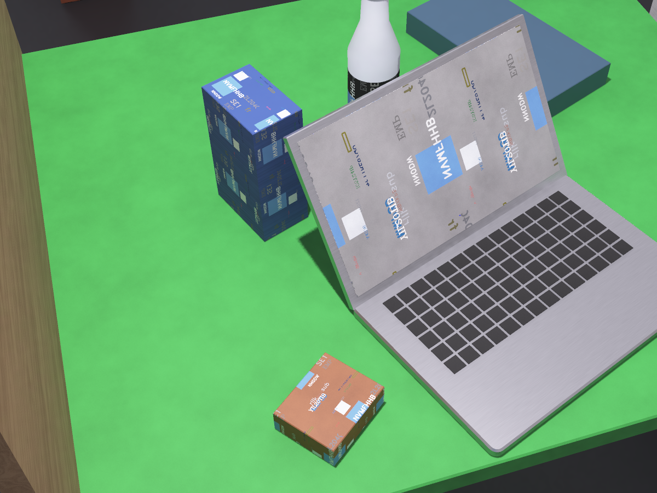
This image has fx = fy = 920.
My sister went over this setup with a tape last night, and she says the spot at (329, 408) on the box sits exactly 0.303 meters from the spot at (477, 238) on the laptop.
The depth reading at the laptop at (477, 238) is 1.118 meters.
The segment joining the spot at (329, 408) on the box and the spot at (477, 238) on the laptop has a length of 0.303 meters.
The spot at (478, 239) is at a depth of 1.117 meters.
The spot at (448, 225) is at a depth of 1.102 meters.
